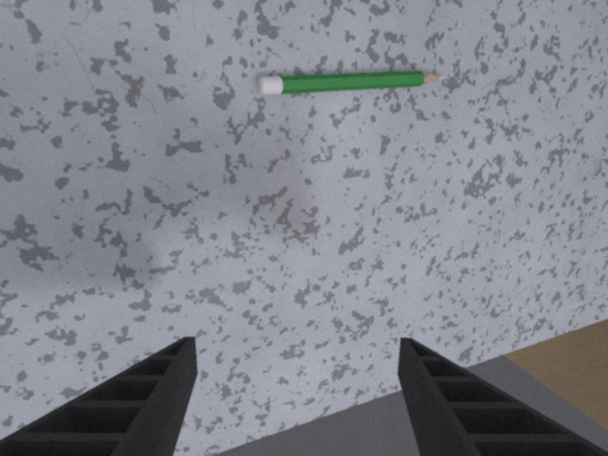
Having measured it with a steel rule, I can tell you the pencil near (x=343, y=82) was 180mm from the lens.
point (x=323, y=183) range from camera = 200mm
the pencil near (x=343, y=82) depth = 180mm
